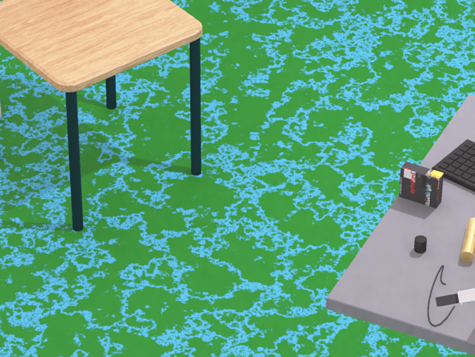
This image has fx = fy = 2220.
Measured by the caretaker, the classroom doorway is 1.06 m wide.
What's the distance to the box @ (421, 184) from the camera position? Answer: 4.5 m
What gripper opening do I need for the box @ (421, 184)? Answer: 0.09 m
